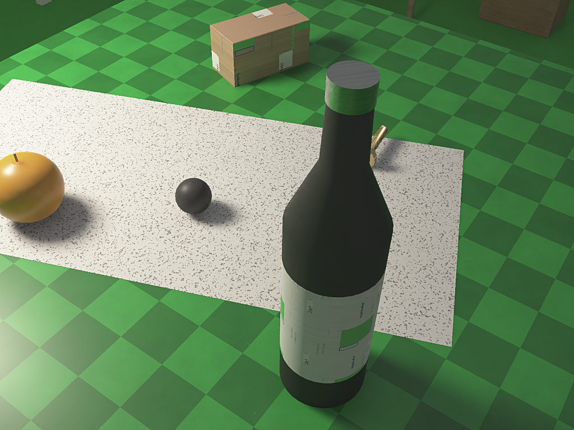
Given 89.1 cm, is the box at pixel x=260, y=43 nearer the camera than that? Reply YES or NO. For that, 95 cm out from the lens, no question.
NO
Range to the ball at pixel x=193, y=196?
73.9 cm
